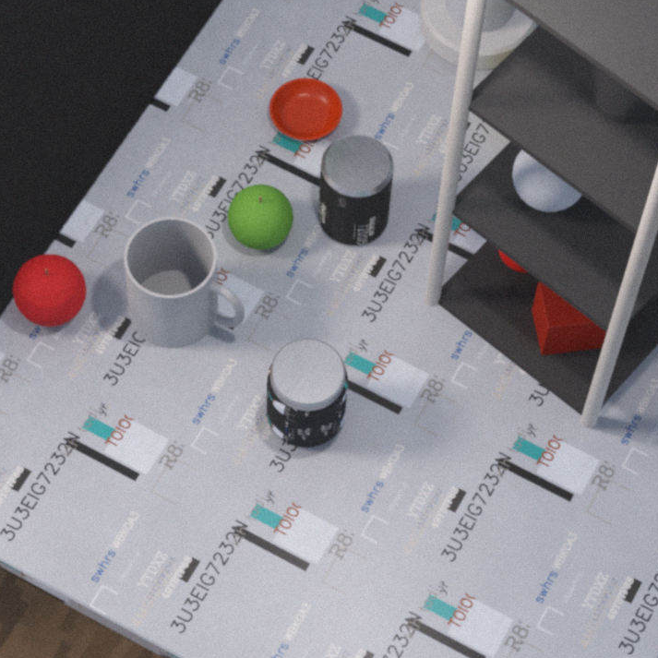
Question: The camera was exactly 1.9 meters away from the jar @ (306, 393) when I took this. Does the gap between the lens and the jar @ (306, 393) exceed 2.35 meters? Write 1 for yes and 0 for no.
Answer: 0

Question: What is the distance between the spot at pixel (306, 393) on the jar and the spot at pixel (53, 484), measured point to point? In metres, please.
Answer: Straight line: 0.23 meters.

